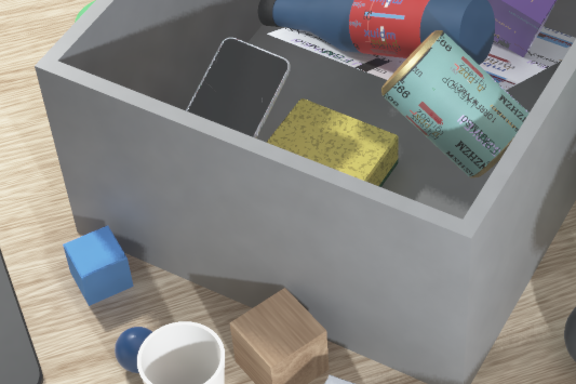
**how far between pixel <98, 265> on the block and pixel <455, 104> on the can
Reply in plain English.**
roughly 0.35 m

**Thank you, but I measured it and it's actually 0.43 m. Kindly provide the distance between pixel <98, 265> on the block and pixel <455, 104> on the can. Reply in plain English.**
It's 0.43 m, as stated.

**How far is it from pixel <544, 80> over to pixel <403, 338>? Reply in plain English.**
0.46 m

